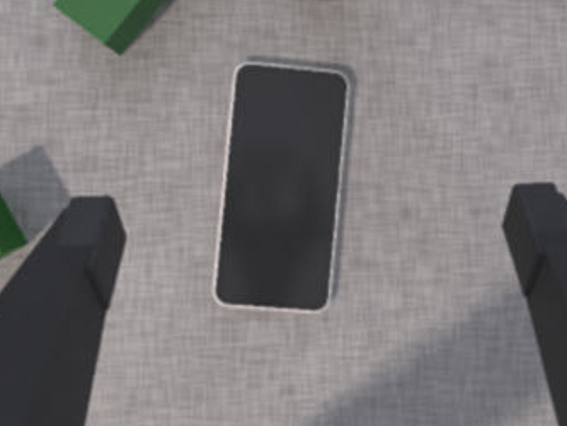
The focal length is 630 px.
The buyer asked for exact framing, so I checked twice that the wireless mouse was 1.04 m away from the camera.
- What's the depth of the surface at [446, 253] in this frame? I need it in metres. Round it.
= 0.38
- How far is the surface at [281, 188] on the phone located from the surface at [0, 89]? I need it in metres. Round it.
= 0.17
